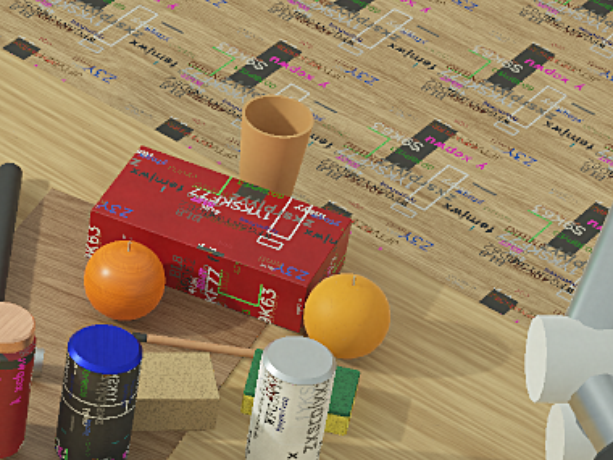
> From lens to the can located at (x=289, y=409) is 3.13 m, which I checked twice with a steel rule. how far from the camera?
It's 3.13 m.
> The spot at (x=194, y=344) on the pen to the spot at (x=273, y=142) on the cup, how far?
0.23 m
